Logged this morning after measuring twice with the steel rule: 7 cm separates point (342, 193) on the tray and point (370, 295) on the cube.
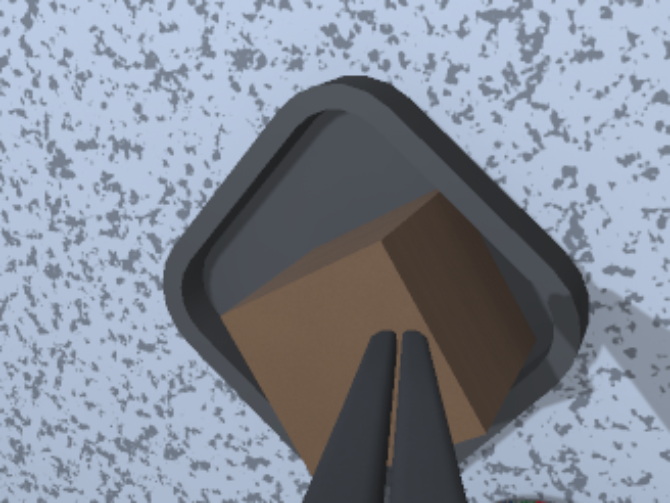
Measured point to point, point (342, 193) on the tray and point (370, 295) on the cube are 7 cm apart.
